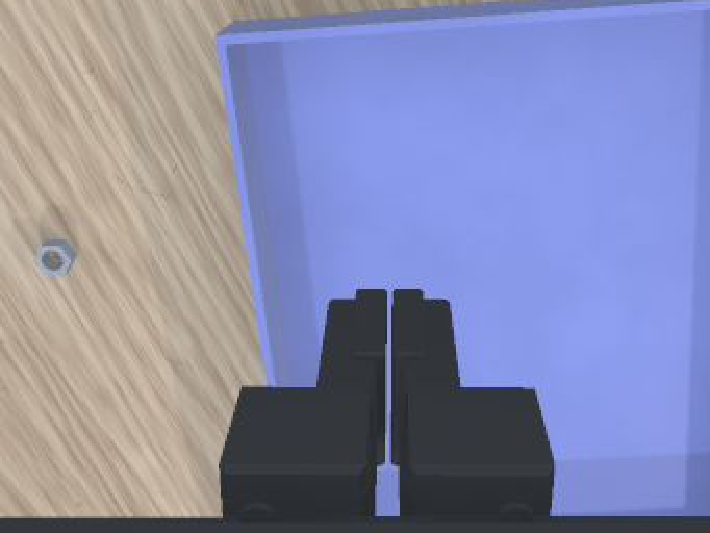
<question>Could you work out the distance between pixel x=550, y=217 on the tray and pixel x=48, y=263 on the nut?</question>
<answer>about 7.7 inches</answer>
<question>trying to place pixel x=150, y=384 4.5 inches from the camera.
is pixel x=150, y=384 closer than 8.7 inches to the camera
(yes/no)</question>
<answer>no</answer>
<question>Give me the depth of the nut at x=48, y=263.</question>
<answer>about 14.2 inches</answer>
